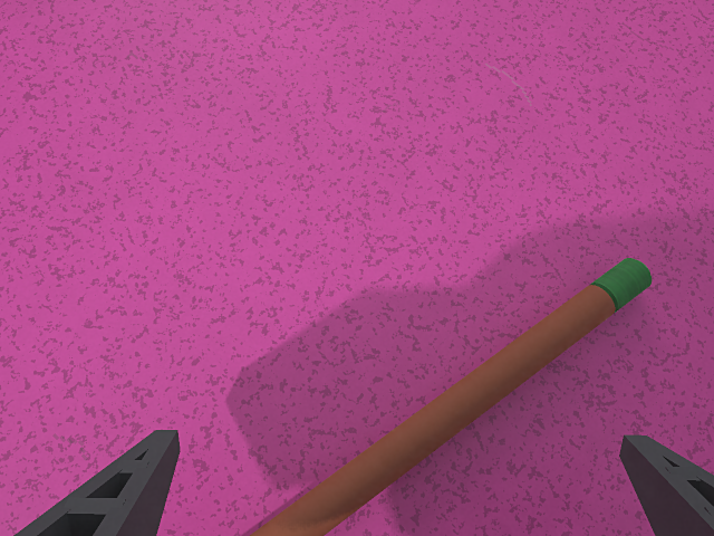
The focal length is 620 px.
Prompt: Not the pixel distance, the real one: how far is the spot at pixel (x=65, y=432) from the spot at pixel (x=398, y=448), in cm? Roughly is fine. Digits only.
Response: 7

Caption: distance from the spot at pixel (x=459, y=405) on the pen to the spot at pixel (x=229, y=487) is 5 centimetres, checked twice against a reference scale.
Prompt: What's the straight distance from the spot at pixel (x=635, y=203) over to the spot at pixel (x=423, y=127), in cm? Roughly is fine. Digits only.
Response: 6

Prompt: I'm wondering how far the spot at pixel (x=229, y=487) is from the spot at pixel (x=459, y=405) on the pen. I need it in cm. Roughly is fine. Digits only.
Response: 5

